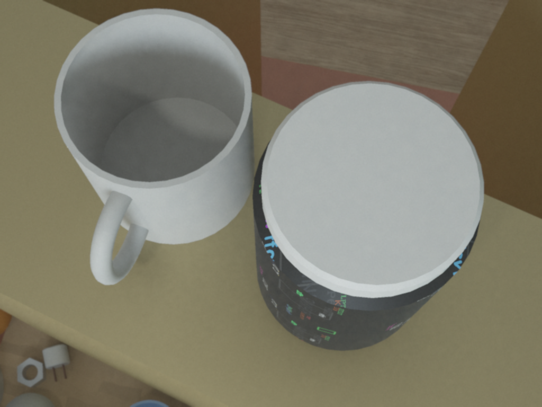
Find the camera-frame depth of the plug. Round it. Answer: Around 1.01 meters
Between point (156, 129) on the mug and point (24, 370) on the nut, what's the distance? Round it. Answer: Around 0.67 meters
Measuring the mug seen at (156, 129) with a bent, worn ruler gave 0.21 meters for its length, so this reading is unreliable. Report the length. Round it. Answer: Around 0.13 meters
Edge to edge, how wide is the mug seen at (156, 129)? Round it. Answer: Around 0.08 meters
